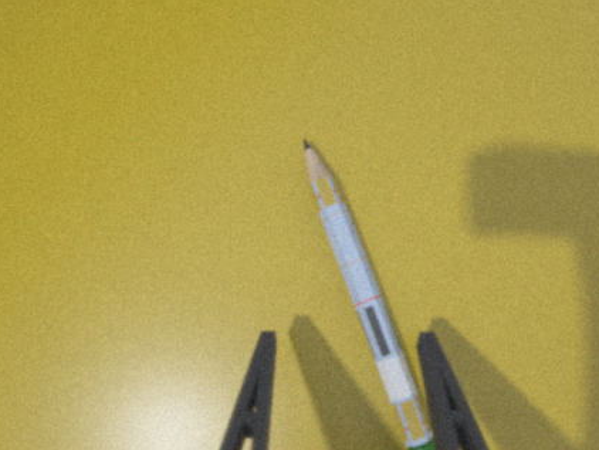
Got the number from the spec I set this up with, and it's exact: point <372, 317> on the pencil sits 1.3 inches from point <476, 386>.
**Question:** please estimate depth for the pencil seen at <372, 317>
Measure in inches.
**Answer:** It's 3.9 inches away.

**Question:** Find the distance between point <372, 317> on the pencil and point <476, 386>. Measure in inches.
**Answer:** 1.3 inches

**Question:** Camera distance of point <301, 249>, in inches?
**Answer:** The camera is 4.4 inches from point <301, 249>.

